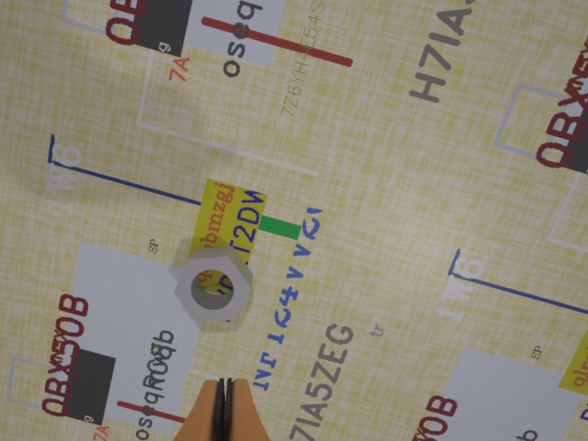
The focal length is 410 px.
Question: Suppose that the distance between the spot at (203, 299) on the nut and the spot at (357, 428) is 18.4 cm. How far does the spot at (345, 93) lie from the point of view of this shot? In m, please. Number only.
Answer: 0.305

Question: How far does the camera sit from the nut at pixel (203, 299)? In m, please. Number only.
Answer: 0.324

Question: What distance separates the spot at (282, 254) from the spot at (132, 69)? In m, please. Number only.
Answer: 0.18

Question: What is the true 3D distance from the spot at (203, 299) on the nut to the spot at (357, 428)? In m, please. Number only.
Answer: 0.184

